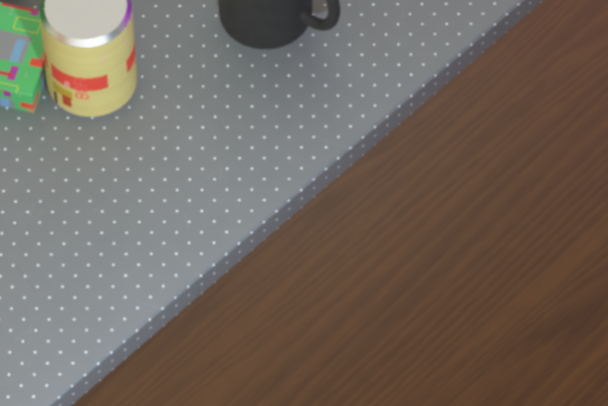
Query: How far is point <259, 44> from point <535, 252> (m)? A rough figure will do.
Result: 1.1 m
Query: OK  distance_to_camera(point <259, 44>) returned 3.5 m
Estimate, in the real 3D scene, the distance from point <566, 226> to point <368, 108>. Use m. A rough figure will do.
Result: 1.1 m
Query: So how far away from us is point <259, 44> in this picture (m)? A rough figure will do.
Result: 3.5 m
